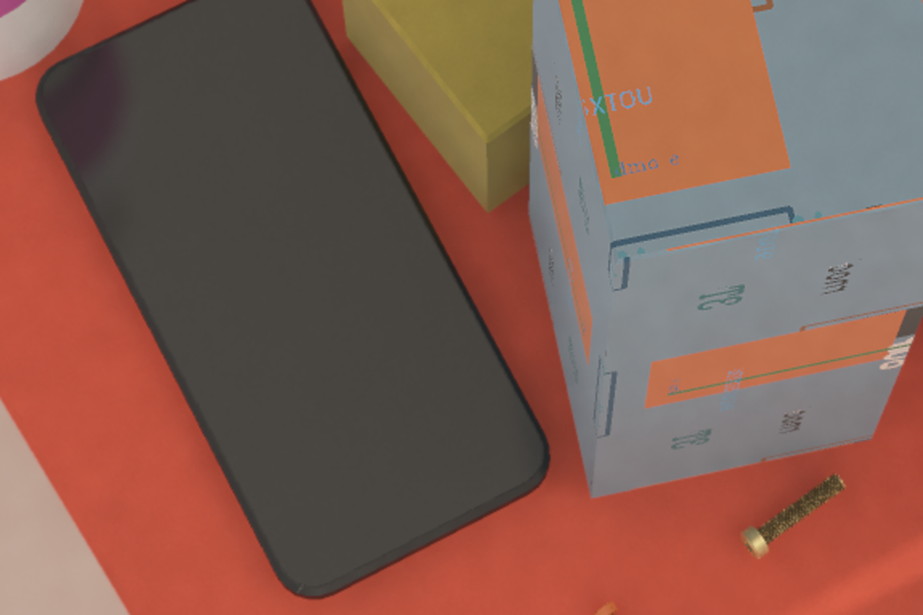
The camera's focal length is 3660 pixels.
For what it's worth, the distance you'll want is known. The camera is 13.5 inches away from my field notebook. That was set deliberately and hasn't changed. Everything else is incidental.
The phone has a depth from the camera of 35.1 inches.
